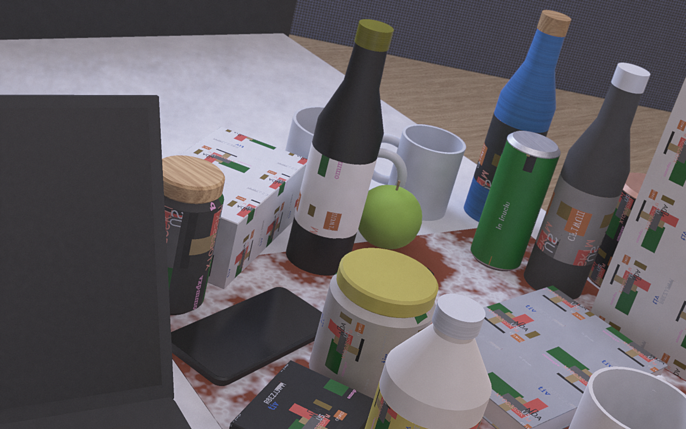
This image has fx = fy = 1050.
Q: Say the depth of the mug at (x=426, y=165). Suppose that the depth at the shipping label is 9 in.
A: Depth: 43 in.
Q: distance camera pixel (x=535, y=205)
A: I'd estimate 40 in.
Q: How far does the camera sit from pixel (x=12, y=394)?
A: It's about 27 in away.
